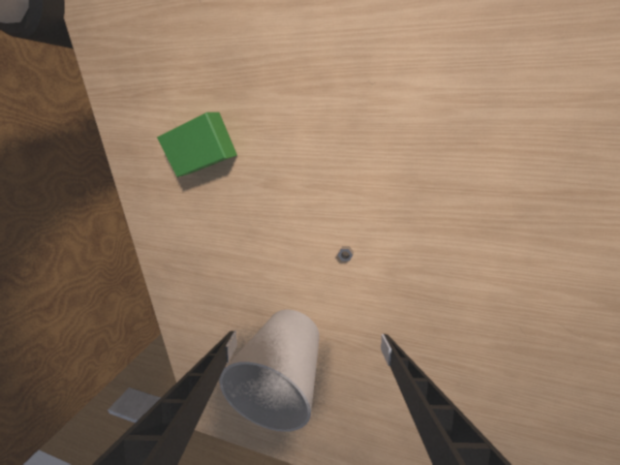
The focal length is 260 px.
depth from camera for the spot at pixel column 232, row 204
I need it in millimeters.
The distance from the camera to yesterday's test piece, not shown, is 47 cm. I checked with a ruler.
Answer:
267 mm
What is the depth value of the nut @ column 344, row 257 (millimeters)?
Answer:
252 mm
